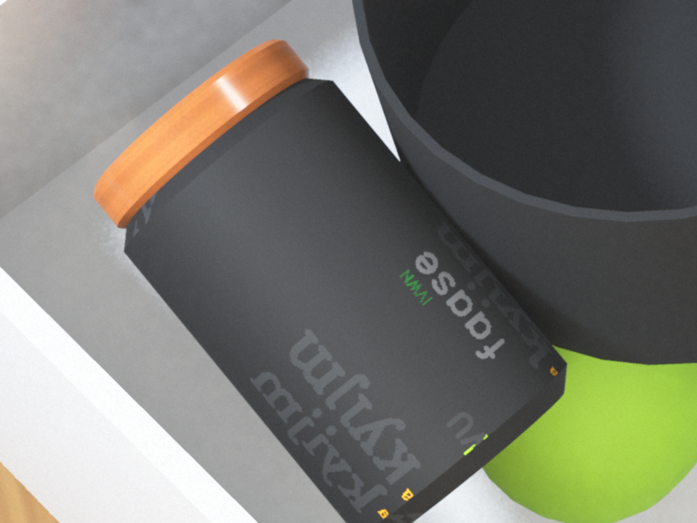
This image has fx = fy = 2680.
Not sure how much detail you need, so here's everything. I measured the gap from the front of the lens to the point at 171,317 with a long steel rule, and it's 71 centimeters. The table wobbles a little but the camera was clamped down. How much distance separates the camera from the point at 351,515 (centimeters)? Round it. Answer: The depth is 60 centimeters.
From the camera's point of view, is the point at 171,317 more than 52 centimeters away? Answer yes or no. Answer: yes
